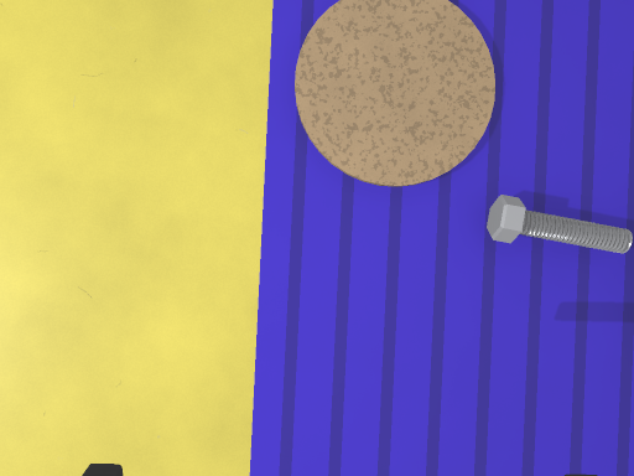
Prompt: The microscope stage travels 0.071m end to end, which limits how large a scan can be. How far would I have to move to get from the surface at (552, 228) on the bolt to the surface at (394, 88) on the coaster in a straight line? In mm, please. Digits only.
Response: 98

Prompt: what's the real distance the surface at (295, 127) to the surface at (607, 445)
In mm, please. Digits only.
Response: 216

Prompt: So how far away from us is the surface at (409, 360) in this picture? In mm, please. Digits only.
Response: 244

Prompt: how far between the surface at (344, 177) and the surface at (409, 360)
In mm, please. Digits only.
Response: 92

